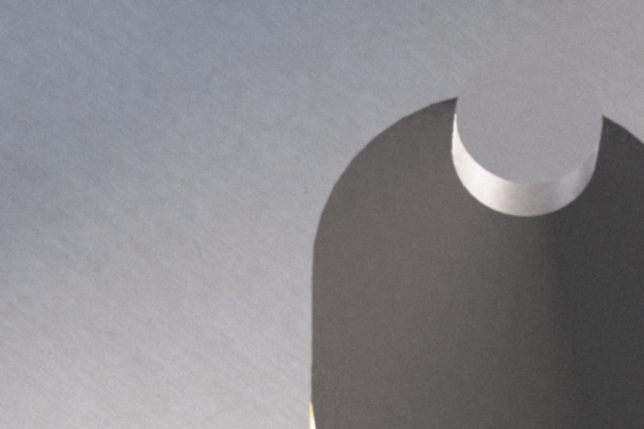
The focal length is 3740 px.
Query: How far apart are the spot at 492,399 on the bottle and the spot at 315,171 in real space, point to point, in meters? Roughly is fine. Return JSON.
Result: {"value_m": 0.3}
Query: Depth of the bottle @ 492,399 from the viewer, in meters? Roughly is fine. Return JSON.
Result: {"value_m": 0.81}
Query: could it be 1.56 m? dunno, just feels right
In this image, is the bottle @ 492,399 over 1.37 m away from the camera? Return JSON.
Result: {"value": false}
